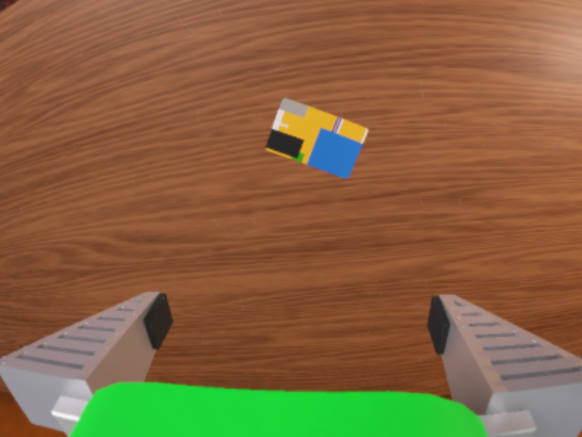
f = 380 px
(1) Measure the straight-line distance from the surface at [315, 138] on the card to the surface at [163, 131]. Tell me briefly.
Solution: Estimated: 155mm.
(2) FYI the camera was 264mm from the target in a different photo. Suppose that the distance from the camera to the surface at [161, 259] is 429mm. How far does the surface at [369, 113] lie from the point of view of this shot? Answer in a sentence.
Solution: It's 346mm away.
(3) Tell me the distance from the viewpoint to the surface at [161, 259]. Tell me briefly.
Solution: 429mm from the camera.
